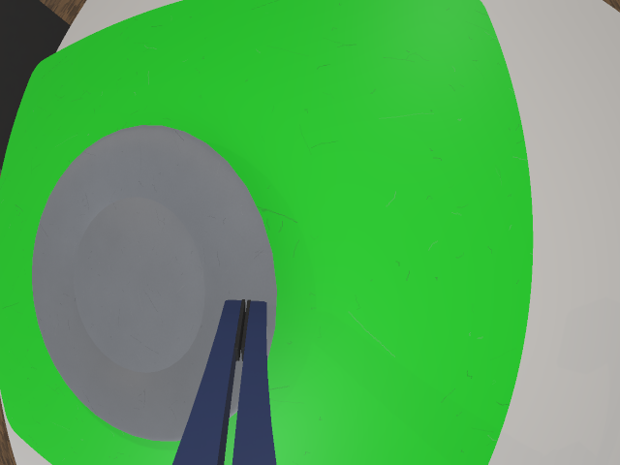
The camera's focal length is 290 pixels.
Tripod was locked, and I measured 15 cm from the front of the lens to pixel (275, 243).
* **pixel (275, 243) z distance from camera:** 15 cm.
